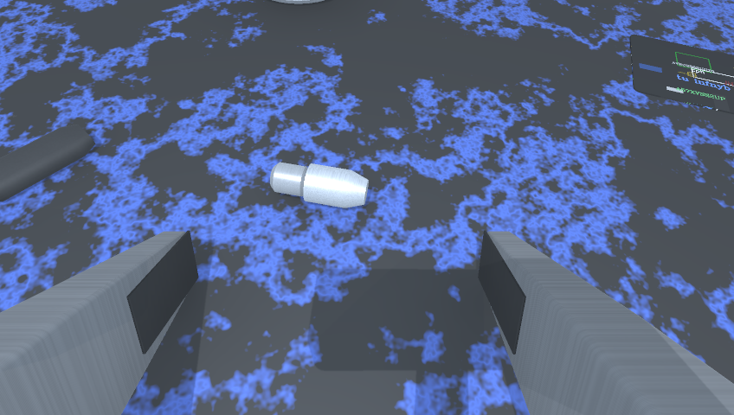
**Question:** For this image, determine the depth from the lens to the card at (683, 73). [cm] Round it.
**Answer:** ~22 cm

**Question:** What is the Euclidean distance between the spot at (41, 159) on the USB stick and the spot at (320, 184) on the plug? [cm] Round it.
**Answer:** ~11 cm

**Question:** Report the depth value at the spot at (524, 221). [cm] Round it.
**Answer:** ~16 cm

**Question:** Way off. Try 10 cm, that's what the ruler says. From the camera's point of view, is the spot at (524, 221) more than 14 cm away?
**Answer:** no

